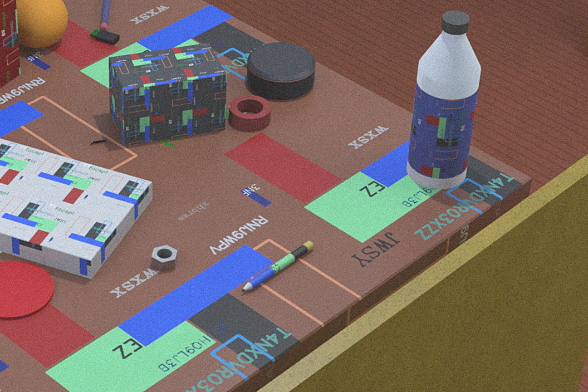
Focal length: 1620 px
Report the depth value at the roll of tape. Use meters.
Around 1.94 m.
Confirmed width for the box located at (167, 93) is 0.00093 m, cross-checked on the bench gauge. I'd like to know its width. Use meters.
About 0.14 m, going by the photo. Is 0.00093 m a typo?
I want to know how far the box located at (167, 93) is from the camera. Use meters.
Around 1.89 m.
